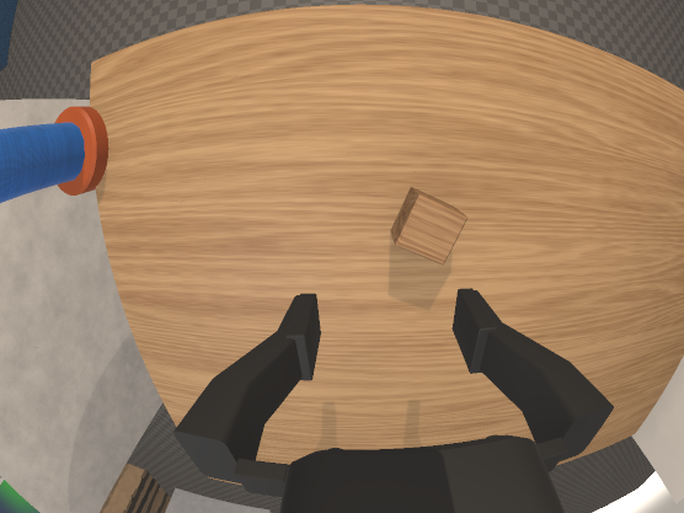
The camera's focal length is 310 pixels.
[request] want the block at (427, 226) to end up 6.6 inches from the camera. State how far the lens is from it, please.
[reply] 7.8 inches.
